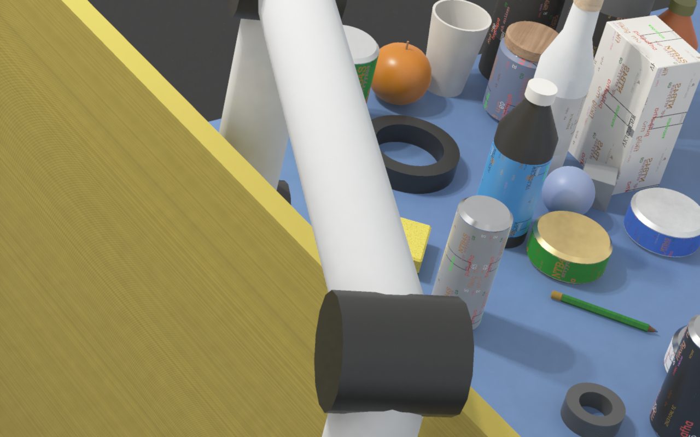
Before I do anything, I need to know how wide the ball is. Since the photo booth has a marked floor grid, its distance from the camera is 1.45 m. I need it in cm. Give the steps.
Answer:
Depth: about 145.0 cm (as stated)
Edges: (542, 187), (594, 192)
Span in the image = sqrt((594 - 542)^2 + (192 - 187)^2) = 52 px
Focal length: about 1690 px
Real span = depth * span in the image / focal length = 145.0 * 52 / 1690 = 4.5 cm
